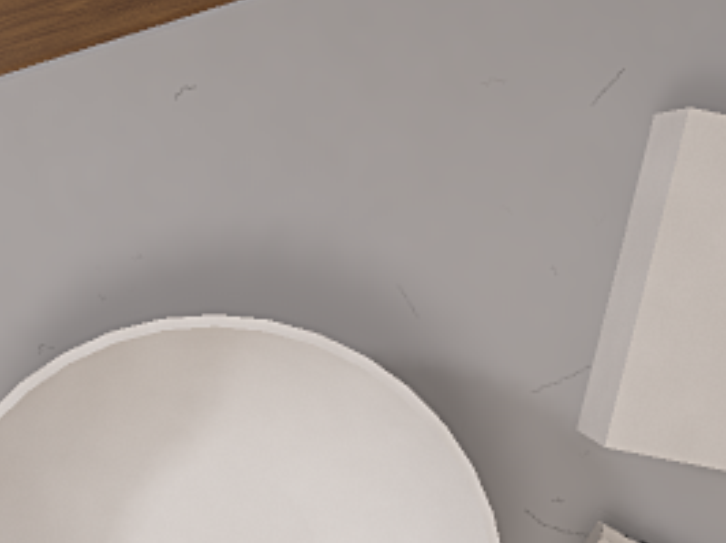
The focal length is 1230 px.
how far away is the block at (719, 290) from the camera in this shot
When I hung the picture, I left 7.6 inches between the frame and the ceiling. 13.9 inches
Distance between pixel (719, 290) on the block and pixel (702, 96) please 2.4 inches
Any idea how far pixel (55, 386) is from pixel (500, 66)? 6.1 inches
